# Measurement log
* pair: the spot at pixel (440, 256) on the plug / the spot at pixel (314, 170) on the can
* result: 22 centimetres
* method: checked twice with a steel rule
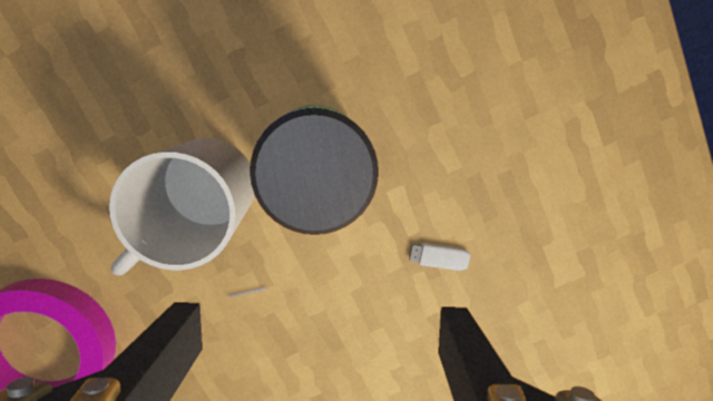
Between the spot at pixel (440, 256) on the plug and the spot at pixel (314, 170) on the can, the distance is 22 centimetres.
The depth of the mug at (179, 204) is 46.6 centimetres.
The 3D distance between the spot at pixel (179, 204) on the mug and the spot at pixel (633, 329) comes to 54.3 centimetres.
